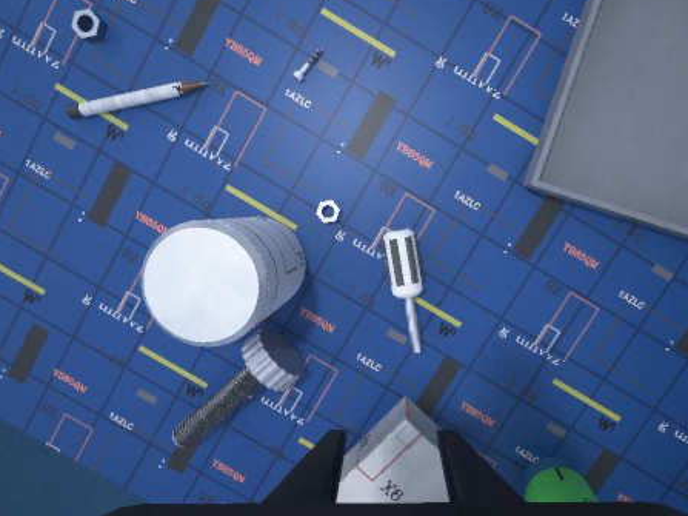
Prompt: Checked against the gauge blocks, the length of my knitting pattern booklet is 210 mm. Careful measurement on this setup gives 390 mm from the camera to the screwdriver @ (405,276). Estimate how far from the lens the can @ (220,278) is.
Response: Roughly 309 mm

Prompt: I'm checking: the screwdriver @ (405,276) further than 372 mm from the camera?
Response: Yes

